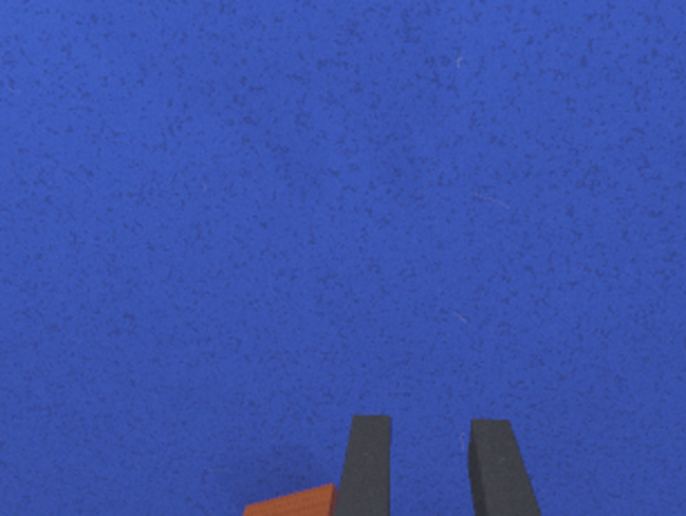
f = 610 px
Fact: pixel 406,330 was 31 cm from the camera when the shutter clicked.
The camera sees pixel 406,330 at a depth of 31 cm.
